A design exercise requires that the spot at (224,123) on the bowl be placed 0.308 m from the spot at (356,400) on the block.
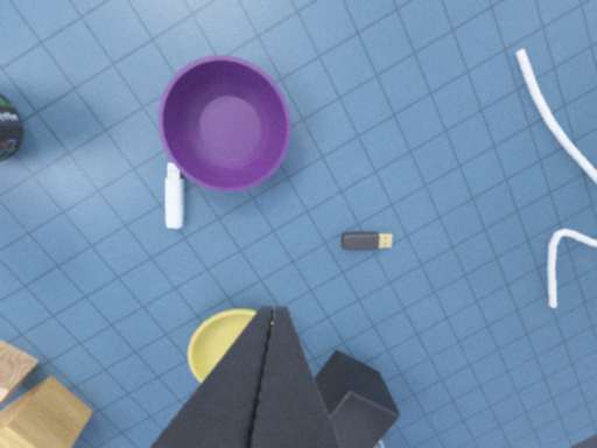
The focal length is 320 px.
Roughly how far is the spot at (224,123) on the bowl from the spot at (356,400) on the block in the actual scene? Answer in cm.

Somewhere around 24.4 centimetres.

